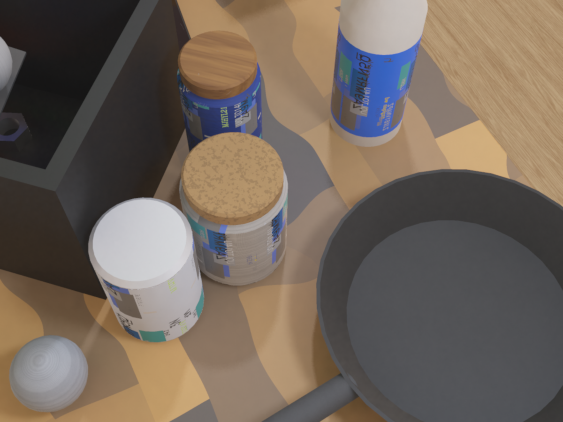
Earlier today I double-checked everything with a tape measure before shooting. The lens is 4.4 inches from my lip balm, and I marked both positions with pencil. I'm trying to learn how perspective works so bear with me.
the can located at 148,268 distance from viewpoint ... 20.6 inches.
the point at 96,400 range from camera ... 23.1 inches.
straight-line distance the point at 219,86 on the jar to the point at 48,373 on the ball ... 9.7 inches.
